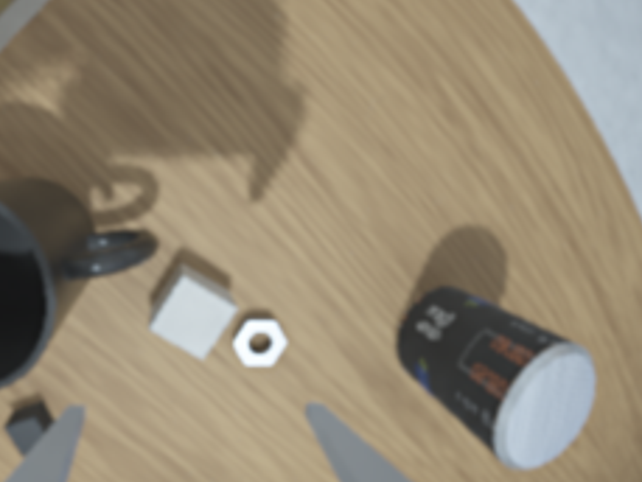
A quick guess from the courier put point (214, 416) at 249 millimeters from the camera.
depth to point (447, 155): 312 millimeters
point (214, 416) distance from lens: 293 millimeters
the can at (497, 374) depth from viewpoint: 220 millimeters
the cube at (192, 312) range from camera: 244 millimeters
